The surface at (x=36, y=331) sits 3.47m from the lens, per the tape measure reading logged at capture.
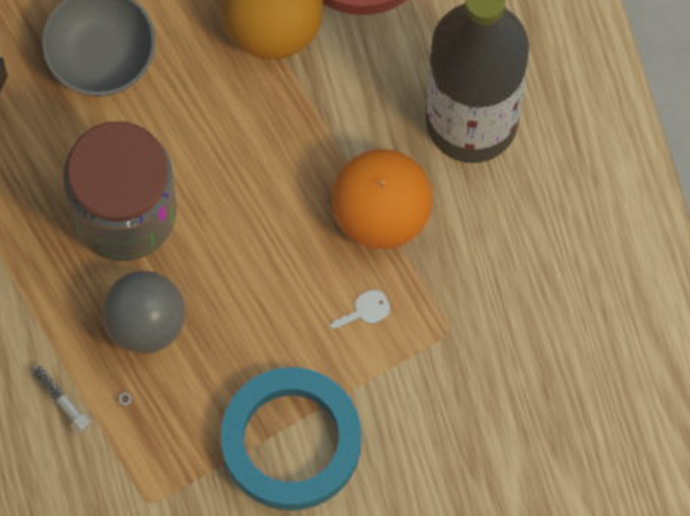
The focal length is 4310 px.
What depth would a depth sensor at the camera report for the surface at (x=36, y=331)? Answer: 3.47m
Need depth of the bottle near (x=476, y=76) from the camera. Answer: roughly 3.31m
